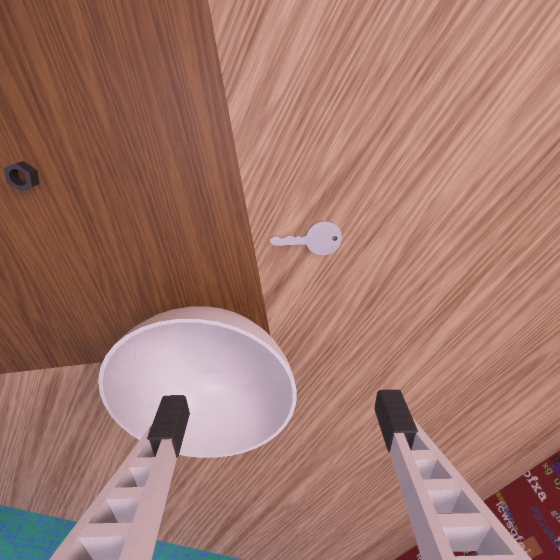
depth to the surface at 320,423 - 0.355m
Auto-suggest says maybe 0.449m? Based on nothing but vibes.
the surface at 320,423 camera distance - 0.355m
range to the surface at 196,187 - 0.231m
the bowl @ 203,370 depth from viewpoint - 0.309m
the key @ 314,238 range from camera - 0.248m
